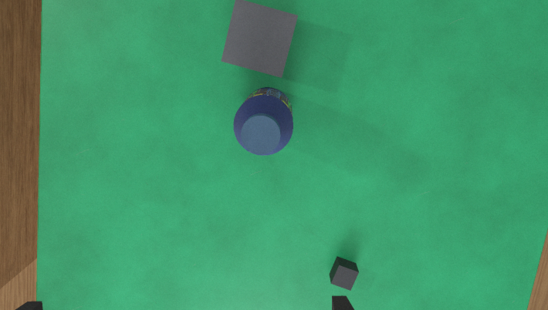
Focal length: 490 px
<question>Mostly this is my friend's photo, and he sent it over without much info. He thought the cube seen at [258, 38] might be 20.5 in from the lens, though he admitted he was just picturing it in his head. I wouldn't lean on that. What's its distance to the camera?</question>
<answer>~17.1 in</answer>
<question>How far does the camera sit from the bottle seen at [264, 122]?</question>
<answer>~14.4 in</answer>
